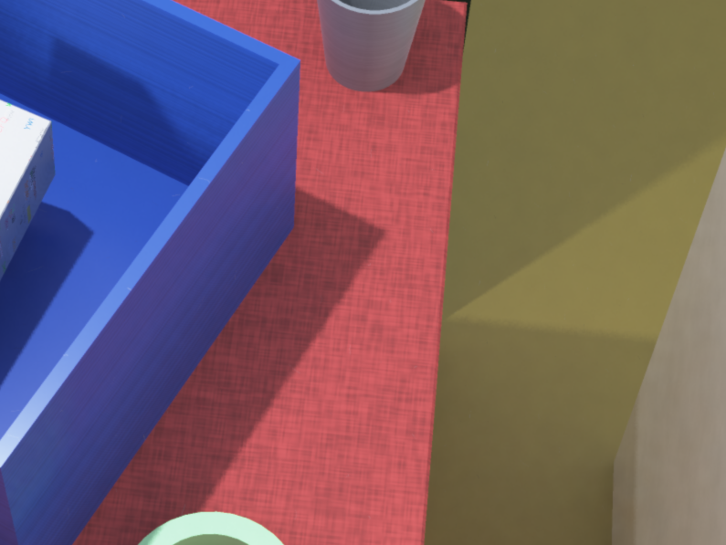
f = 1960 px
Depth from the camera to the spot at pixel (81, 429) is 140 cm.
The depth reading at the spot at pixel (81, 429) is 140 cm.
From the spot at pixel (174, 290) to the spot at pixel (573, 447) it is 123 cm.
